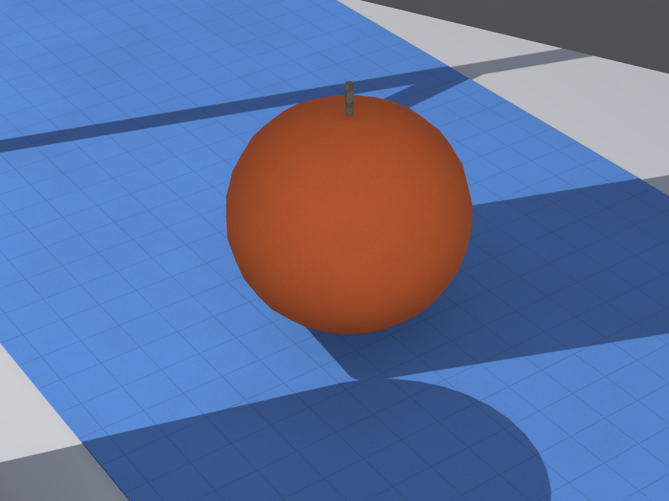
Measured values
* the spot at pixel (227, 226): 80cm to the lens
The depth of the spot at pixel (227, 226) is 80cm.
